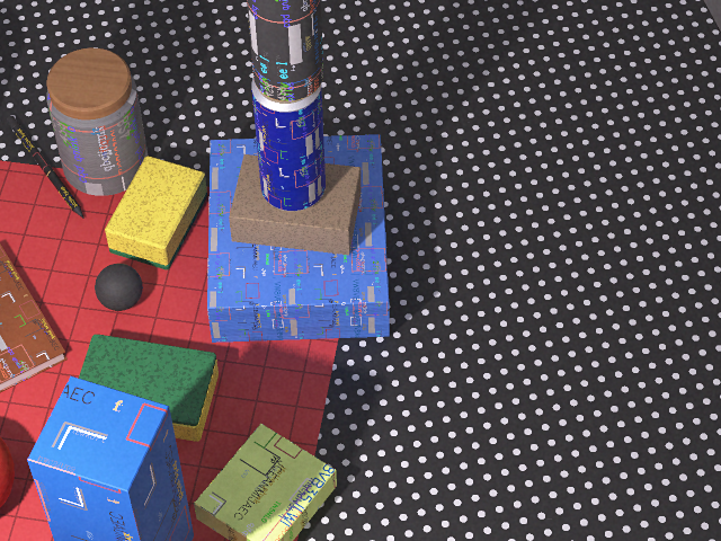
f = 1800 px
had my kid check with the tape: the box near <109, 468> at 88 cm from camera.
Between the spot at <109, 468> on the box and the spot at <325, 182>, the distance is 26 cm.
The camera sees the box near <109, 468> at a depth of 88 cm.
